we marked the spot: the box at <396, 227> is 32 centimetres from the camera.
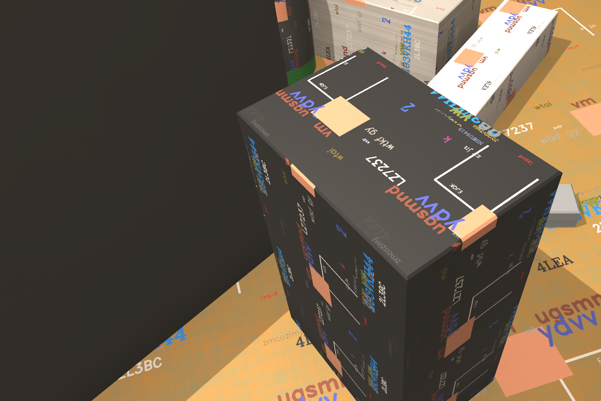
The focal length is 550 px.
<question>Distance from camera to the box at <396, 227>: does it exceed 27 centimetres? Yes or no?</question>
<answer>yes</answer>
